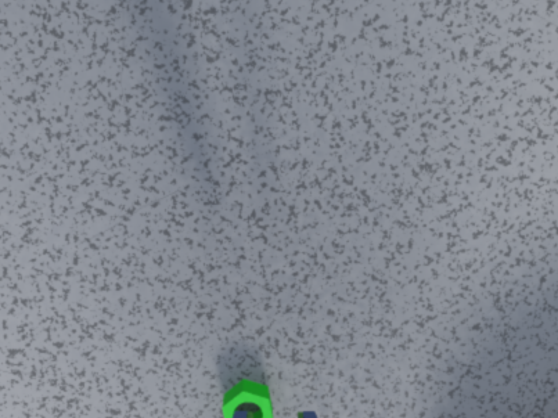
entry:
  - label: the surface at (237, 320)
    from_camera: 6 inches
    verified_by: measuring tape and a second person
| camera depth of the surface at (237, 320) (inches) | 6 |
